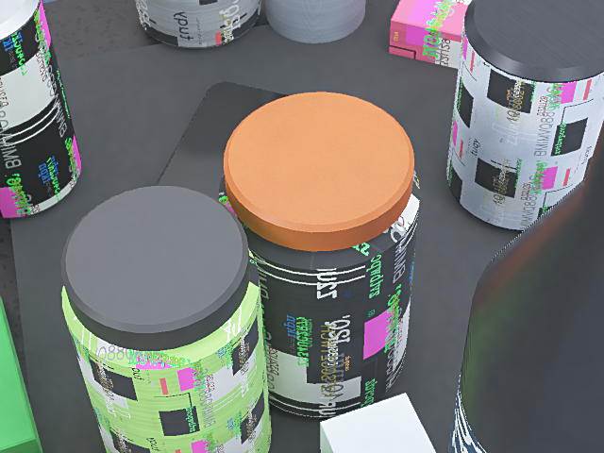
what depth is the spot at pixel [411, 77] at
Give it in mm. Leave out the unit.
656

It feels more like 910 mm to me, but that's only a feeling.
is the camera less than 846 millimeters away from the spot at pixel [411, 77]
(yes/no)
yes

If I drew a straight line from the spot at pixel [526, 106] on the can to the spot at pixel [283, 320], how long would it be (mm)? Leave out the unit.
151

